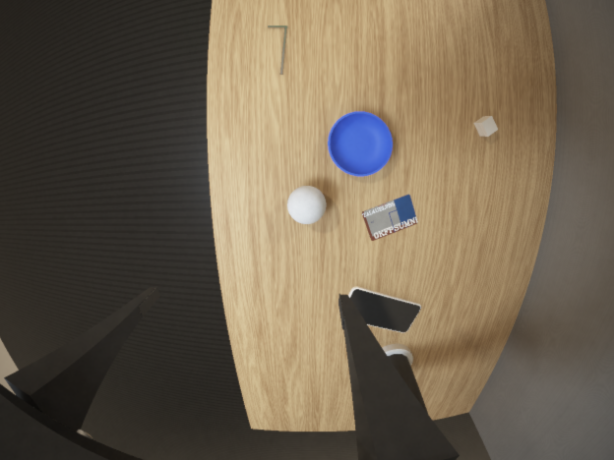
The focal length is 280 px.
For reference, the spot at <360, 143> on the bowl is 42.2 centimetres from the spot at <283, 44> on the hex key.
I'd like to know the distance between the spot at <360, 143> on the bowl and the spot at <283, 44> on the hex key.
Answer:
42.2 centimetres
